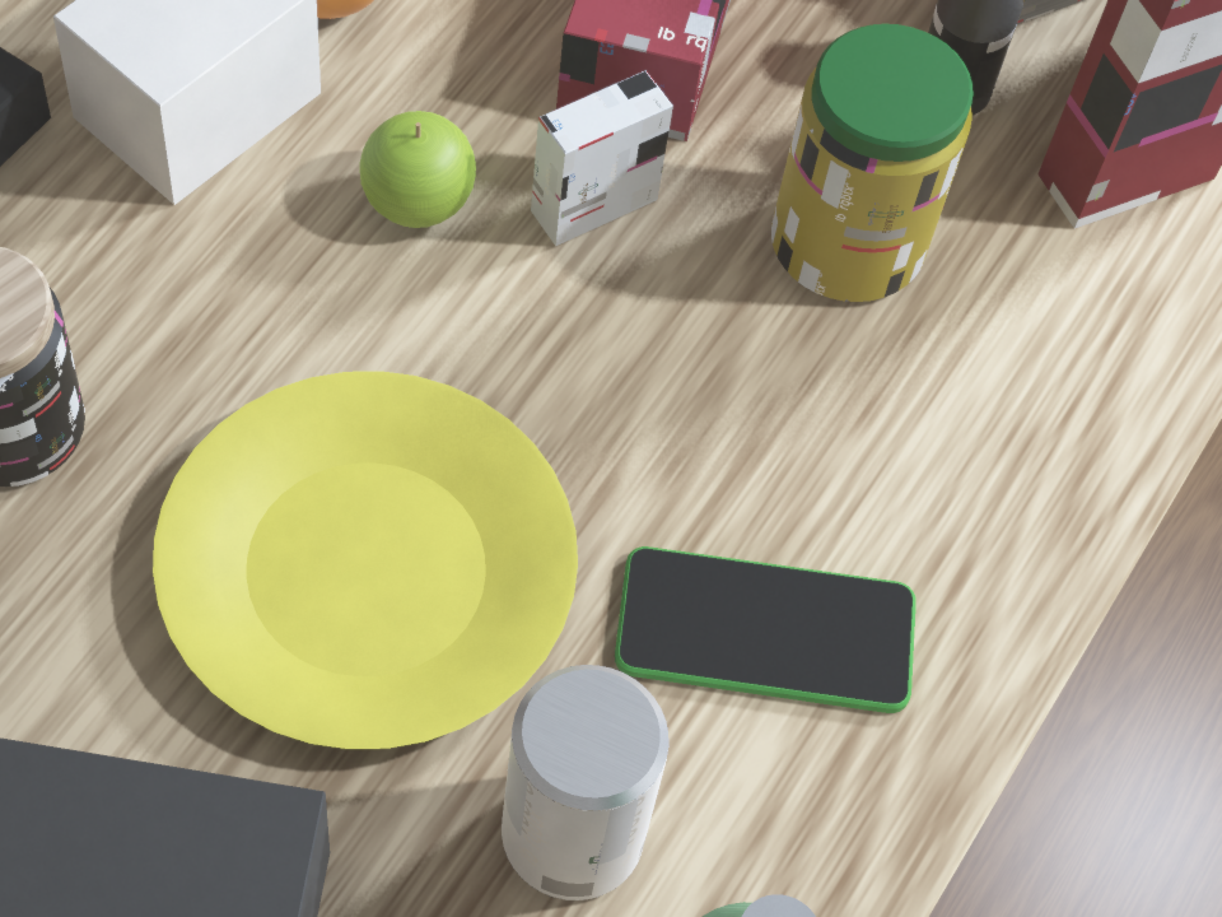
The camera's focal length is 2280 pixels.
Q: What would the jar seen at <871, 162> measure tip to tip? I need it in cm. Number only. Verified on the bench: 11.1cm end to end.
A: 11.1
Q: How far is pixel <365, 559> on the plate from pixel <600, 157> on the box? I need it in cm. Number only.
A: 18.1
